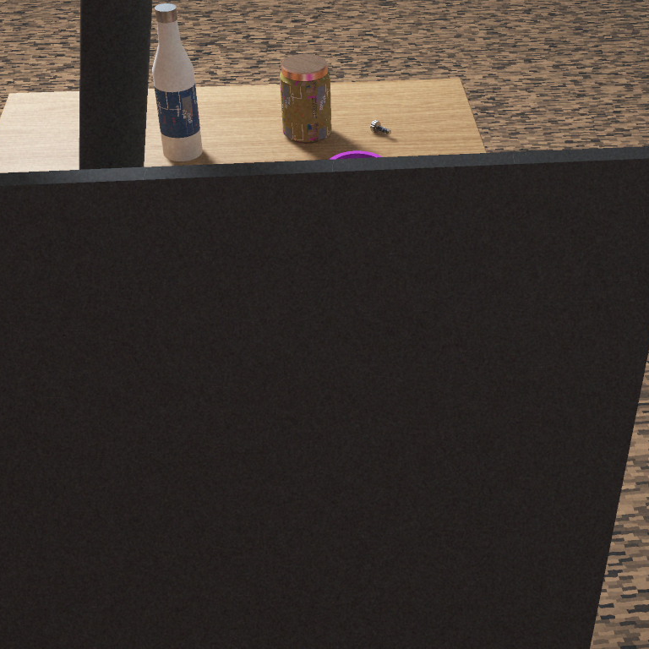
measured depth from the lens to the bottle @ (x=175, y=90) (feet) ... 5.3
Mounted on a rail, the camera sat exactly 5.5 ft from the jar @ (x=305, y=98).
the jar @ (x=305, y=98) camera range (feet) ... 5.5
